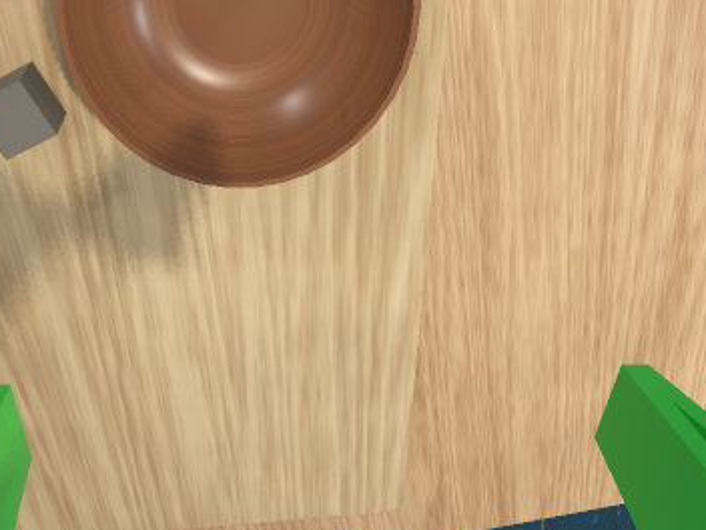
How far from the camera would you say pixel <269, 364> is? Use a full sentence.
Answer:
The range from the camera to pixel <269, 364> is 457mm.
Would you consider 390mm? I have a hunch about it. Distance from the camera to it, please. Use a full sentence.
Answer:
The scene depth at pixel <269, 364> is 457mm.
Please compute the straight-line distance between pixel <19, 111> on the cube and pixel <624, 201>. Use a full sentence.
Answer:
The straight-line distance between pixel <19, 111> on the cube and pixel <624, 201> is 331mm.
